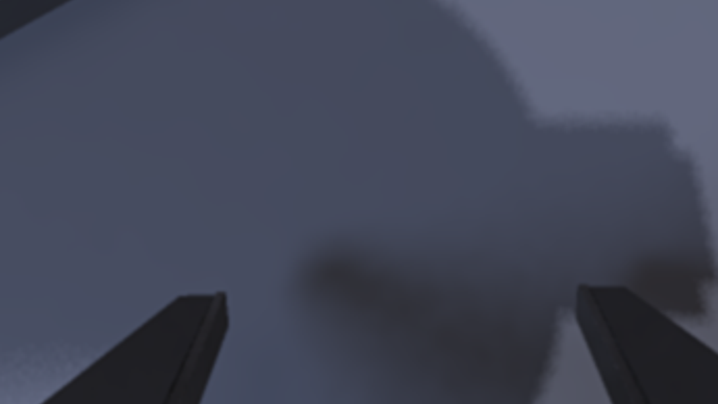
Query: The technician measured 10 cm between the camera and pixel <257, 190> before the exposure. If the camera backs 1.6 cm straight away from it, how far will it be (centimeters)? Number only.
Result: 11.6
